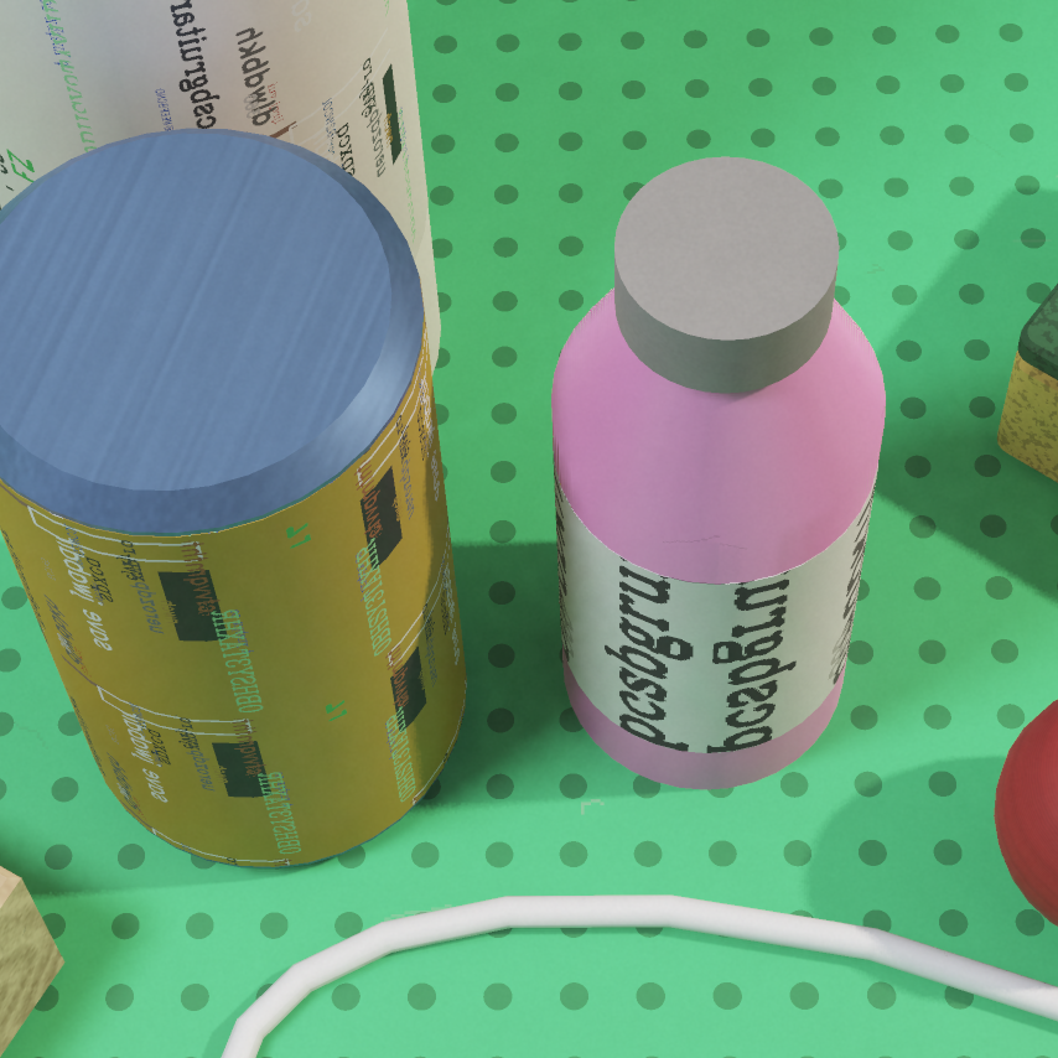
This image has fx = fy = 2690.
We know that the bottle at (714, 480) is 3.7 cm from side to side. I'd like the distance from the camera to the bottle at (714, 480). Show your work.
Physical size = 3.7 cm (given)
Endpoints: (554, 473), (876, 473)
Size in pixels = 876 - 554 = 322 px
Depth = focal length * physical size / size in pixels = 2690 * 3.7 / 322 = 30.9 cm
